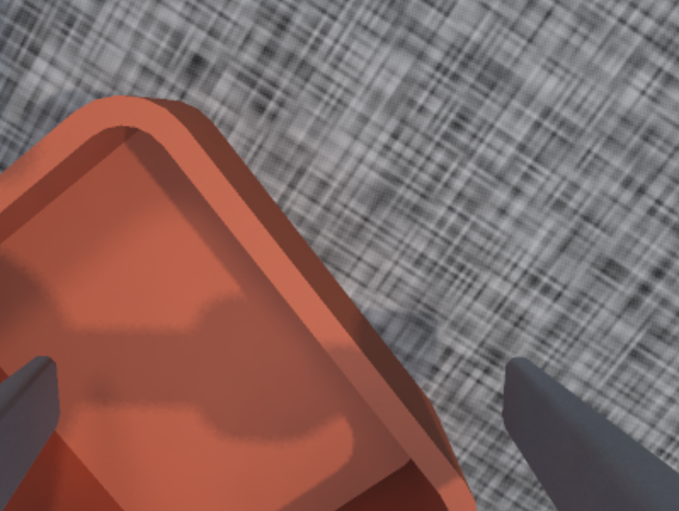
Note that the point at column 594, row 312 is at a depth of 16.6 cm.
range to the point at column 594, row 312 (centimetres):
16.6
